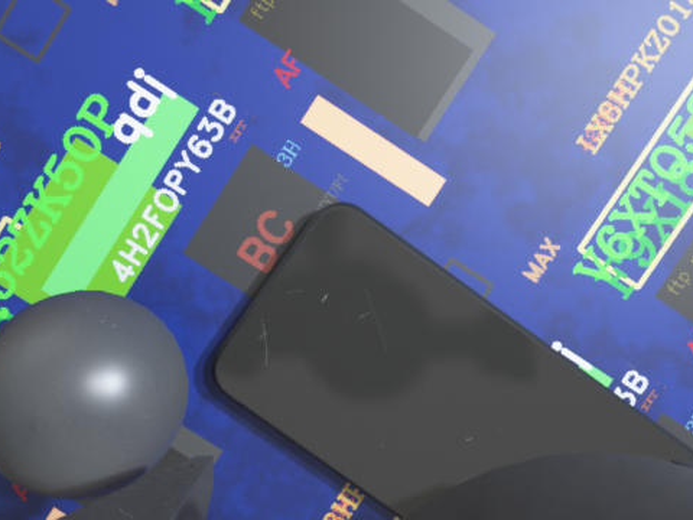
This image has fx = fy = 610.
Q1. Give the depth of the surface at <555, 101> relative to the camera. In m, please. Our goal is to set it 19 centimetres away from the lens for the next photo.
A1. roughly 0.2 meters

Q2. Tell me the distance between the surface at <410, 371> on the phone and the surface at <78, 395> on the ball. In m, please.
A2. roughly 0.099 meters

